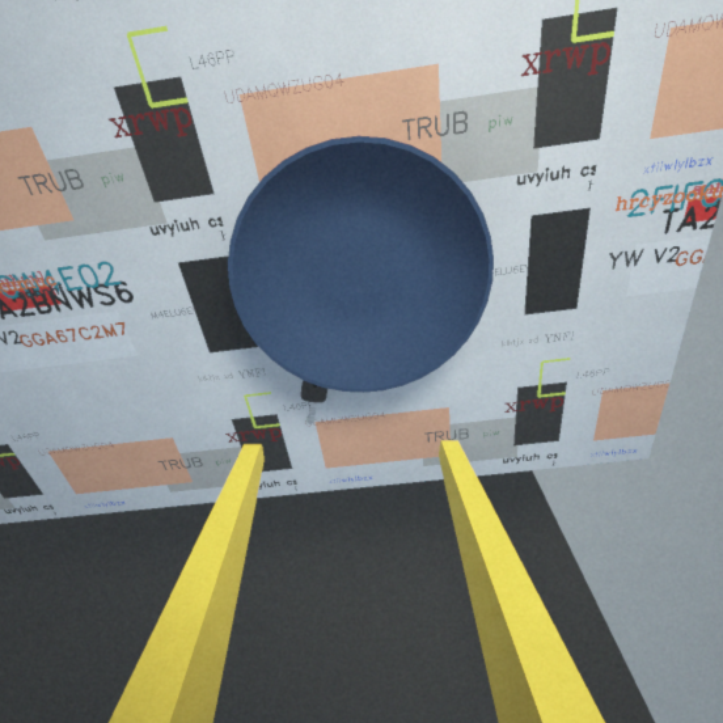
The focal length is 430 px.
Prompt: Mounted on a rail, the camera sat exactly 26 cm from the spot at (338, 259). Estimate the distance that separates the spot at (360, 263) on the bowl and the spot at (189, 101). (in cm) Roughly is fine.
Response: approximately 12 cm

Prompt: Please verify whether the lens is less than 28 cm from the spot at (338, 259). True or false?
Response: true

